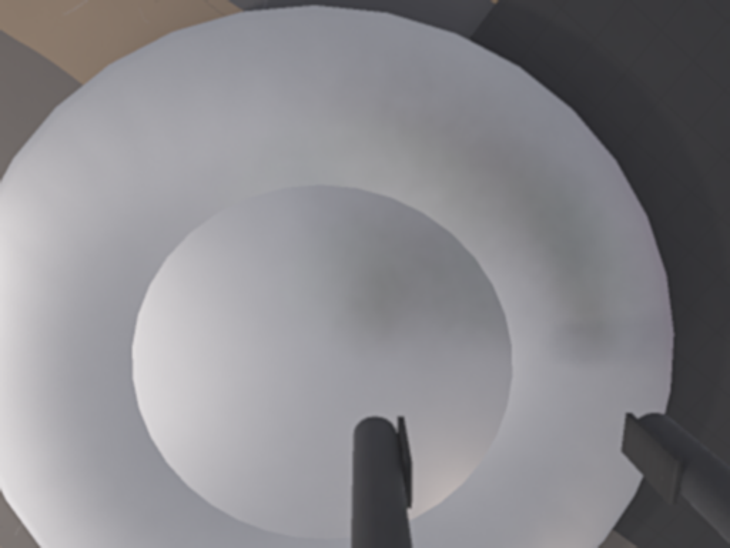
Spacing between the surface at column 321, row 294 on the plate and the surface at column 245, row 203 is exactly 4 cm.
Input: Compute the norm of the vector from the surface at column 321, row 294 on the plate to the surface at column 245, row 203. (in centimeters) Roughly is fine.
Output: I get 4 cm.
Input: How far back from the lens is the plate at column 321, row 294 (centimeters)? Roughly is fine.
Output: The depth is 17 cm.
